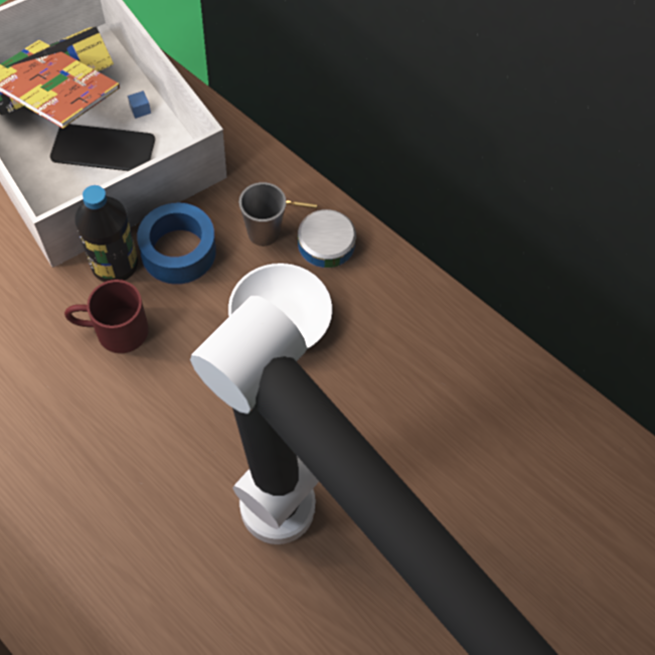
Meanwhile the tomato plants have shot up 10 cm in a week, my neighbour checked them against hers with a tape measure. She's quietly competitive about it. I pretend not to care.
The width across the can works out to 8 cm.
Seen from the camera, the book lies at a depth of 141 cm.
